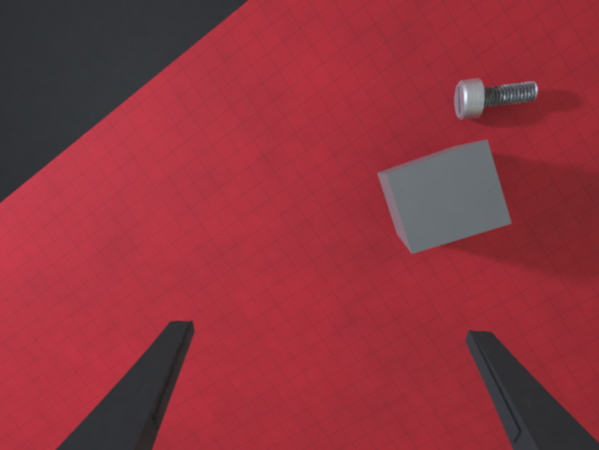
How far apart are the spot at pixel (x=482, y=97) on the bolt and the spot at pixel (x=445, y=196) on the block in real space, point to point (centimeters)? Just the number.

7.1

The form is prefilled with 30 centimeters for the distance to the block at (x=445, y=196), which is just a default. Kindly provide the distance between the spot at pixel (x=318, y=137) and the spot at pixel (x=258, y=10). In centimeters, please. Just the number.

9

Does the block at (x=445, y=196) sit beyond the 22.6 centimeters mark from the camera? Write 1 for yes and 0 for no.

0

